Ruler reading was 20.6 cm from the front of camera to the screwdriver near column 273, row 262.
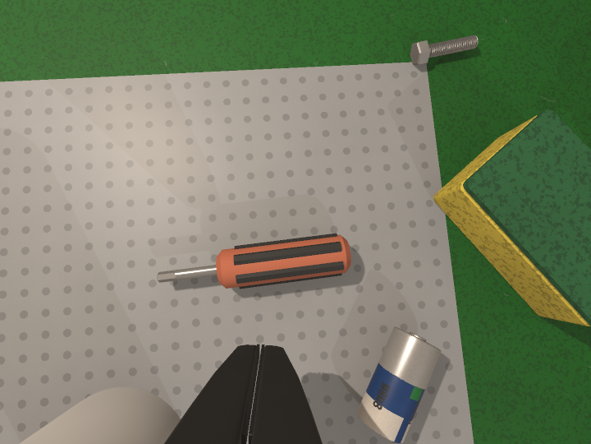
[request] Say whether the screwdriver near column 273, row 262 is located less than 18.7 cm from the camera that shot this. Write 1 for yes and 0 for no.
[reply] 0
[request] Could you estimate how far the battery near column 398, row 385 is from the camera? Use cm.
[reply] The camera is 19.7 cm from the battery near column 398, row 385.
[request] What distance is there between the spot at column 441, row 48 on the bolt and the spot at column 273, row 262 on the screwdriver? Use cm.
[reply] Straight line: 19.7 cm.
